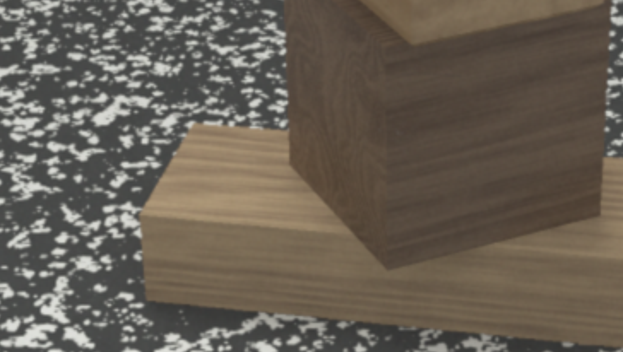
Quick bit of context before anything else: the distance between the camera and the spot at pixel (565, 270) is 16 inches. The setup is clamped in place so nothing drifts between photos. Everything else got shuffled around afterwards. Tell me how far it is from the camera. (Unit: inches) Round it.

16 inches

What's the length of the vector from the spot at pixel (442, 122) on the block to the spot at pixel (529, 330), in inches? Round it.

2 inches

